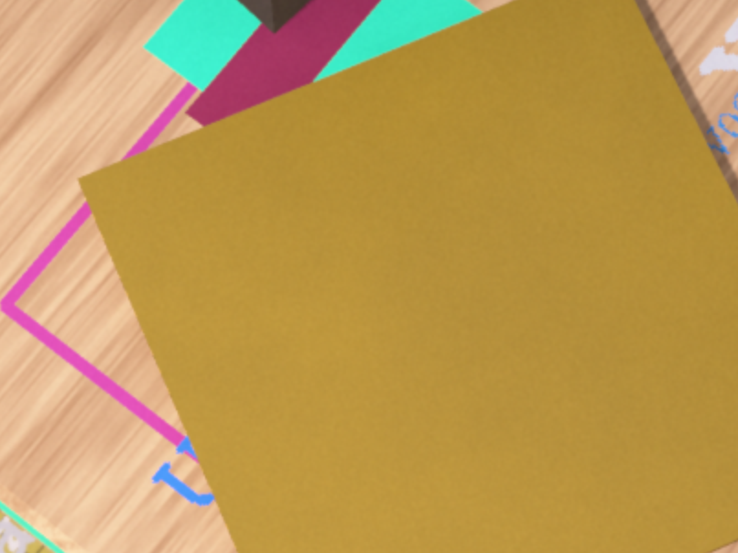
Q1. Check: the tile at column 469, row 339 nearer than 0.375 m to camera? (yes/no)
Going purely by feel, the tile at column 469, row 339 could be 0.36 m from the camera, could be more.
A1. yes

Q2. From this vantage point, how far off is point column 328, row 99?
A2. 0.336 m

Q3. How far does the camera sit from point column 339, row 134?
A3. 0.335 m

